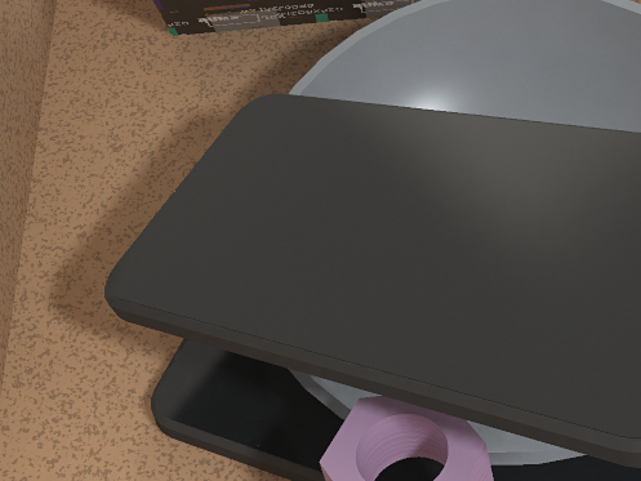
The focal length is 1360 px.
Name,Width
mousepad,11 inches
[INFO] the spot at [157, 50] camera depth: 18 inches
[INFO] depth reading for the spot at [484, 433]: 13 inches
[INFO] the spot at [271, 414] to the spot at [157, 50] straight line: 6 inches
